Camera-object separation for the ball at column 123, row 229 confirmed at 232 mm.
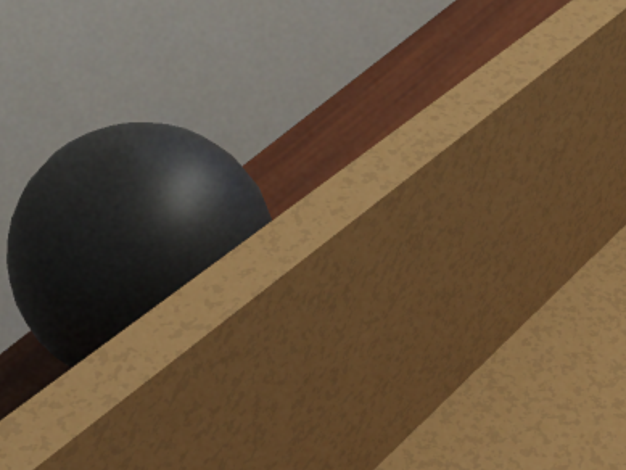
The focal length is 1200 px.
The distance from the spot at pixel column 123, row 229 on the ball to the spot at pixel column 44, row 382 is 57 mm.
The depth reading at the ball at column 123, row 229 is 232 mm.
